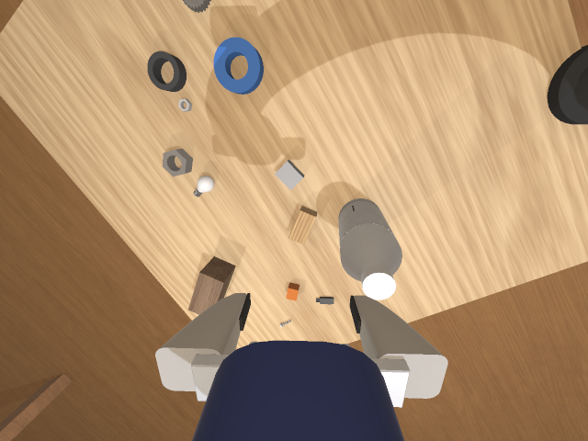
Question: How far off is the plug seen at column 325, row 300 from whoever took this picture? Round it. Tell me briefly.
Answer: It's roughly 46 centimetres from the lens.

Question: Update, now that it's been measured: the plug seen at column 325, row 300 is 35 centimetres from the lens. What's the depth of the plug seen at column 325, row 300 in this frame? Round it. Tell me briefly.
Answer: It's 35 centimetres away.

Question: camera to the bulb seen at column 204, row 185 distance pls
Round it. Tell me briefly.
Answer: That's 30 centimetres.

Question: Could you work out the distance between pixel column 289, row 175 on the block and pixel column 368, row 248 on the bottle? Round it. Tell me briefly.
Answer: Straight line: 13 centimetres.

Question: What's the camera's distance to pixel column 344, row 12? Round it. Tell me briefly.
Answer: That's 24 centimetres.

